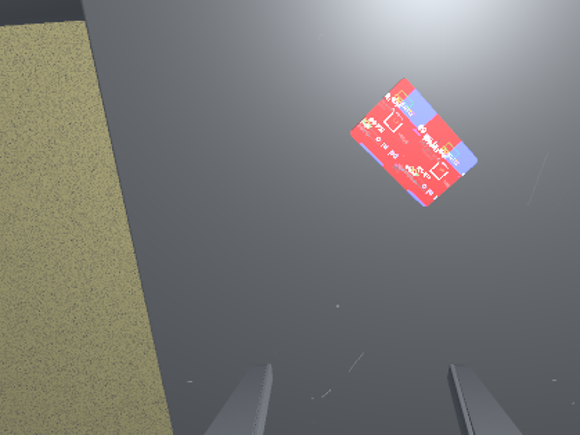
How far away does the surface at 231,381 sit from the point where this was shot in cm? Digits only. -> 43.1
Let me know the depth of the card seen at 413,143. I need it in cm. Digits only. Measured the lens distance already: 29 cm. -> 29
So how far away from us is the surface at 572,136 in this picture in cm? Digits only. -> 28.1
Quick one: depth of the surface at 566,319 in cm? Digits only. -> 34.4
